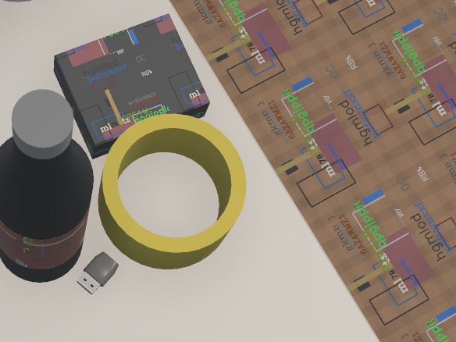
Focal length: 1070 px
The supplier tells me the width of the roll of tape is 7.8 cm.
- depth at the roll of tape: 61.1 cm
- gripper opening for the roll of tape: 7.8 cm
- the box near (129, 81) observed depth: 61.1 cm
